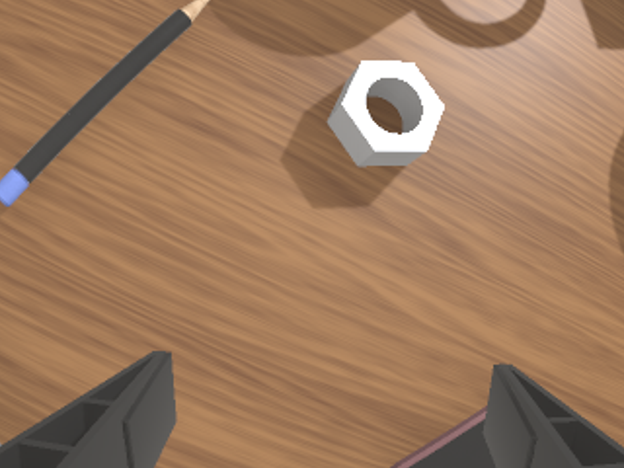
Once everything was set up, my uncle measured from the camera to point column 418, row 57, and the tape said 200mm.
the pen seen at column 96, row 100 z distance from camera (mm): 162
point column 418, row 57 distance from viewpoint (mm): 200
